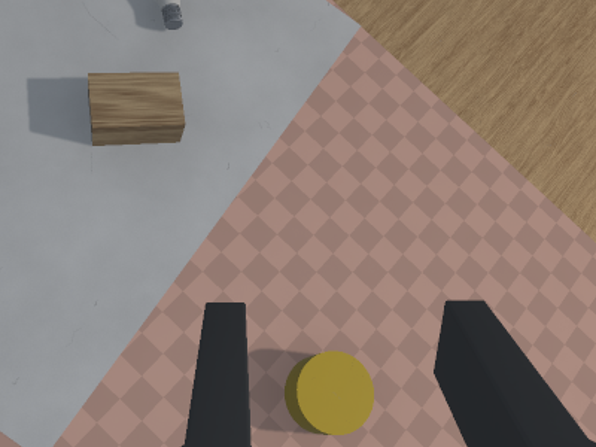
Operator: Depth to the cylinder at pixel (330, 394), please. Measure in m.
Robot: 0.344
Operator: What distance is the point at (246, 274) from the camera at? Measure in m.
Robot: 0.374
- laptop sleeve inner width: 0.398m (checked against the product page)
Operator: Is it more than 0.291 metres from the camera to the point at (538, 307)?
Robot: yes
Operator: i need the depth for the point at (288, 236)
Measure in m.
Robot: 0.39
